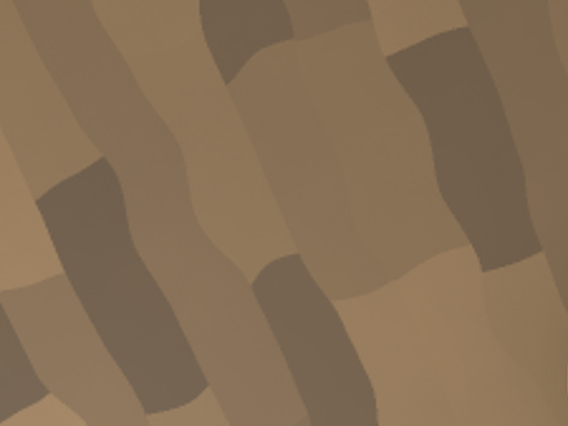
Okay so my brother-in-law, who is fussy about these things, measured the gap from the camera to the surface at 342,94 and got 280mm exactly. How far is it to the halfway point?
140mm
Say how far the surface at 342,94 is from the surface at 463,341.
Approximately 96mm
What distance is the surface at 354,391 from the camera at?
Approximately 296mm
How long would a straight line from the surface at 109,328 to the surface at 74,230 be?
Approximately 37mm
